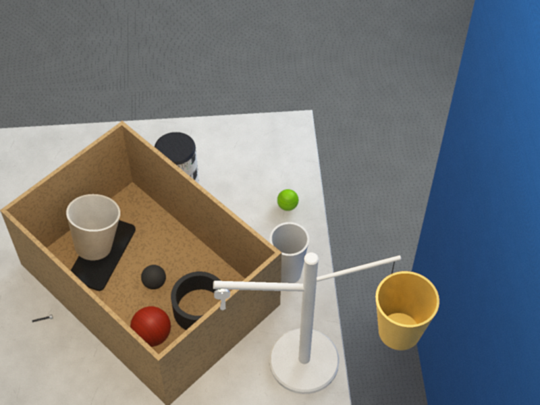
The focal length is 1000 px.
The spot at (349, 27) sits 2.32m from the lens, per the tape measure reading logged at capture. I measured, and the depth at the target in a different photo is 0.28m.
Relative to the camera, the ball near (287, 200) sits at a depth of 1.32m.
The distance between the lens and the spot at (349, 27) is 2.32m.
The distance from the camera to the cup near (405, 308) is 1.11m.
